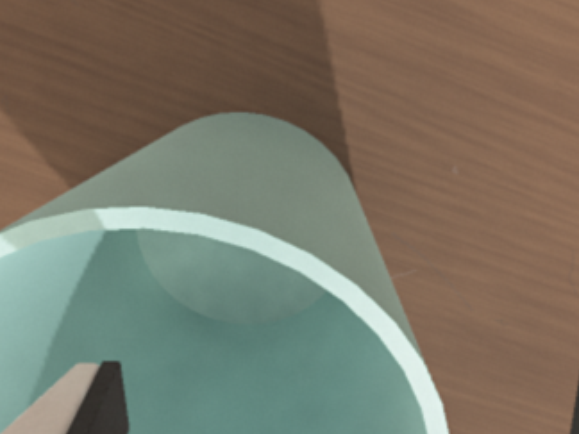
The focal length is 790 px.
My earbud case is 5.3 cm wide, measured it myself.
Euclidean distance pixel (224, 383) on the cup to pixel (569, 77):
11.4 cm.
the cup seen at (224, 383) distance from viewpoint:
19.8 cm.
